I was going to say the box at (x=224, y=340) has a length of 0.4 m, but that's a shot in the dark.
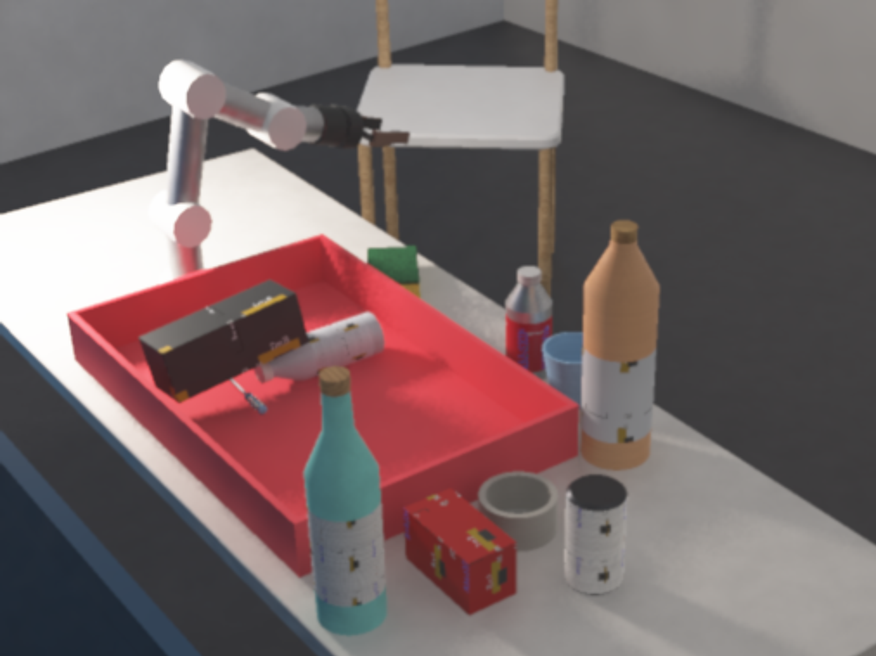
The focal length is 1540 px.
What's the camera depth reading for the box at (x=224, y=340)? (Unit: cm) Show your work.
Actual size: about 20.3 cm
Edges: (151, 373), (298, 308)
Apparent size = sqrt((298 - 151)^2 + (373 - 308)^2) = 161 px
Distance = focal length * actual size / apparent size = 1540 * 20.3 / 161 = 194.2 cm
